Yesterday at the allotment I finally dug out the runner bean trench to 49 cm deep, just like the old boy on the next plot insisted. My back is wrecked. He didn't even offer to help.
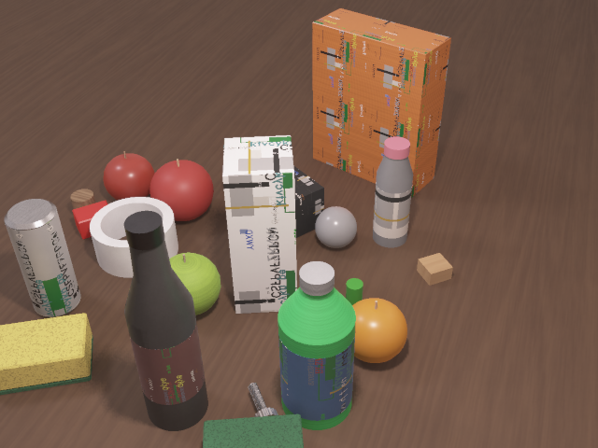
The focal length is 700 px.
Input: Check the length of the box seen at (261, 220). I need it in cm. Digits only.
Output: 20
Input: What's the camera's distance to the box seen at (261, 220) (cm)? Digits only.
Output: 72.1
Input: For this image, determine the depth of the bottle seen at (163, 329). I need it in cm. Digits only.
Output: 59.2
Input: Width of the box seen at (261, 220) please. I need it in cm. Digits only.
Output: 6.9
